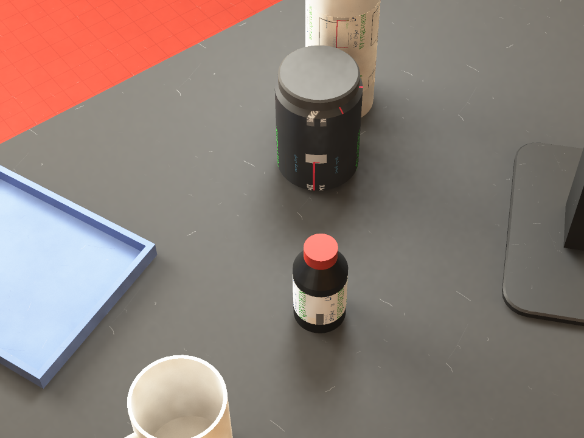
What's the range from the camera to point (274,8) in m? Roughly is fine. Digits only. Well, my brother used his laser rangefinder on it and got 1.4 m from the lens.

1.4

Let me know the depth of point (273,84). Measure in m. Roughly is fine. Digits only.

1.31

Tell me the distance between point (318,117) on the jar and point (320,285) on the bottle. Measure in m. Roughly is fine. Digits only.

0.19

